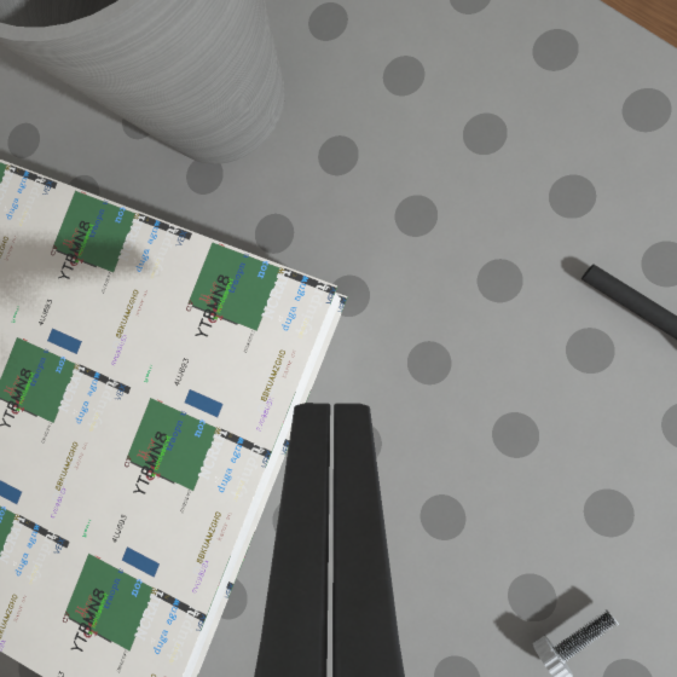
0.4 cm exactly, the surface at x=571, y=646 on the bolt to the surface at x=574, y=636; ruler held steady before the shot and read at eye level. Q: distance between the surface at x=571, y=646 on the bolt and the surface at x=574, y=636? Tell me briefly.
Based on your figure, 0.4 cm.
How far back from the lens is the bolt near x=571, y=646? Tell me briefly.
17.4 cm from the camera.
